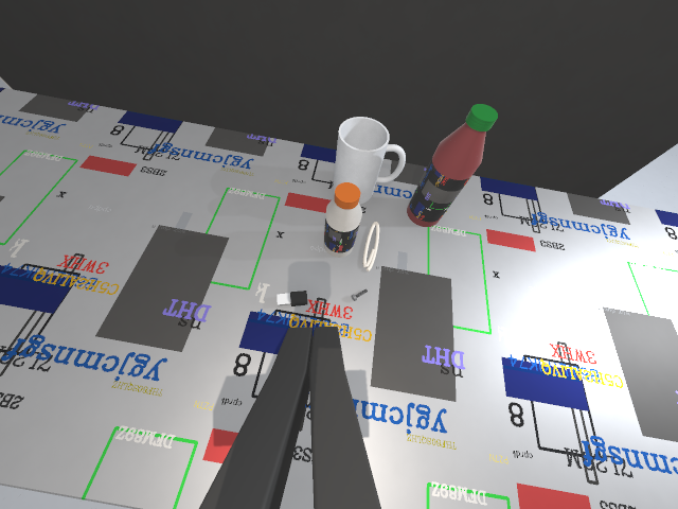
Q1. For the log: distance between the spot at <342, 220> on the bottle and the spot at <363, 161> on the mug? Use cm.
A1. 10.2

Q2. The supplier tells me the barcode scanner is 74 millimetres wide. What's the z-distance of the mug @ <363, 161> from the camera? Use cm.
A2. 37.5

